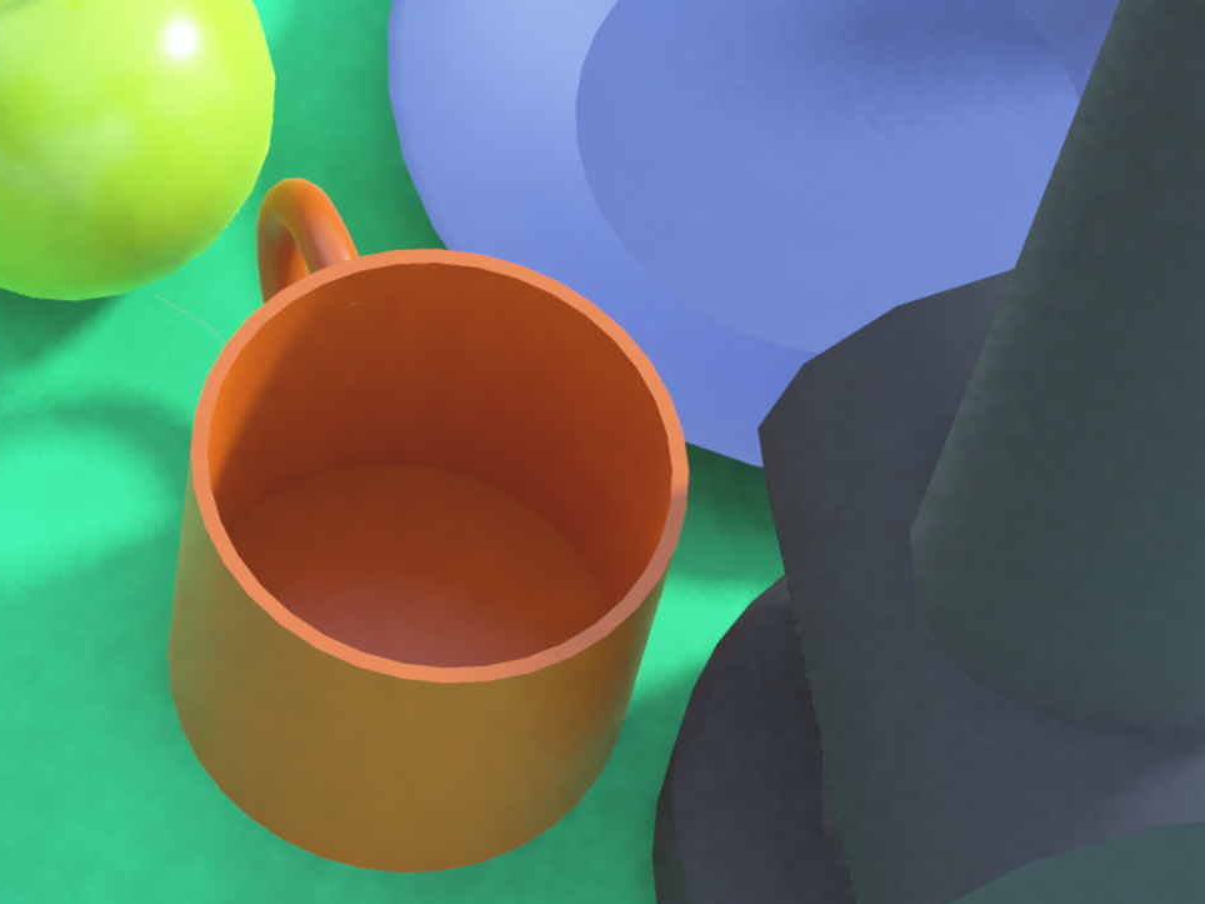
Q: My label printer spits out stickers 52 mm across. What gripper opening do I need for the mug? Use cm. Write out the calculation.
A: Distance from the camera ≈ 86.6 cm
Opposite edges: (187, 480), (653, 622)
Size in the image = √((653 - 187)² + (622 - 480)²) = 487 px
Focal length ≈ 4750 px
Physical size = distance from the camera × size in the image / focal length = 86.6 × 487 / 4750 = 8.9 cm
